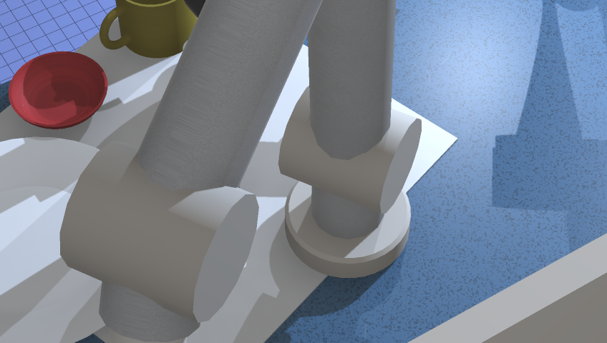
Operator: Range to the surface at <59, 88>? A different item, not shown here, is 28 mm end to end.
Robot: Roughly 1563 mm
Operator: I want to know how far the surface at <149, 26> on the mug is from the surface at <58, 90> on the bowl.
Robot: Roughly 125 mm
